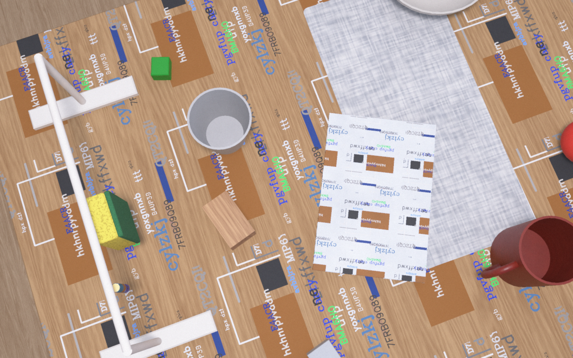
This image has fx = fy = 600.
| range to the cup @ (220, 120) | 88.7 cm |
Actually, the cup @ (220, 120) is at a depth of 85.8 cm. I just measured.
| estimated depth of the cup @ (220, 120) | 85.8 cm |
